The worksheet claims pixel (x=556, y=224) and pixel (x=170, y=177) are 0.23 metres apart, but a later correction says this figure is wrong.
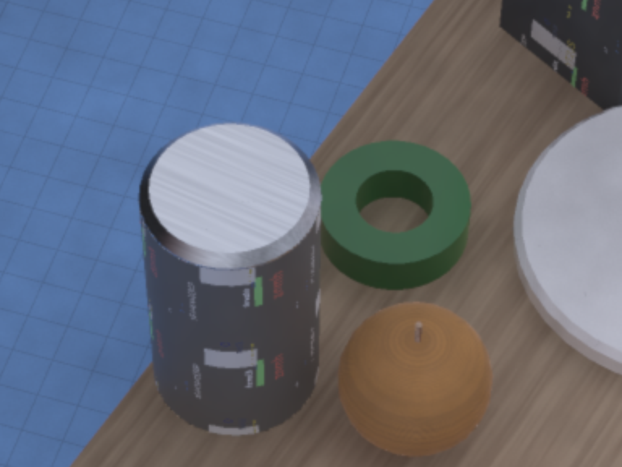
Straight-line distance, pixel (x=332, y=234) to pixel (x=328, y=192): 0.021 metres.
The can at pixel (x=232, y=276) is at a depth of 0.896 metres.
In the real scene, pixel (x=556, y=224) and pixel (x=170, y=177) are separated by 0.195 metres, point to point.
